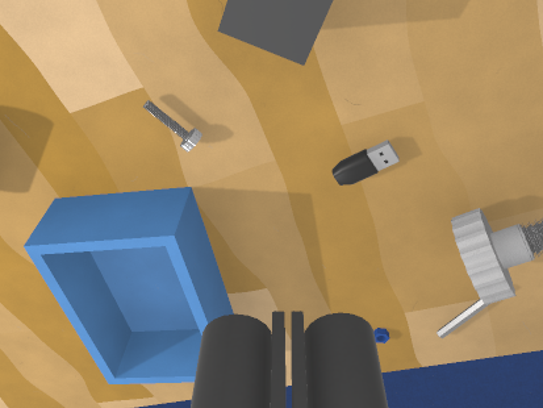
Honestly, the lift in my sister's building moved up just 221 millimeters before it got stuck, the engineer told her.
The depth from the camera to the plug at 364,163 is 271 millimeters.
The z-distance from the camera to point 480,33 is 234 millimeters.
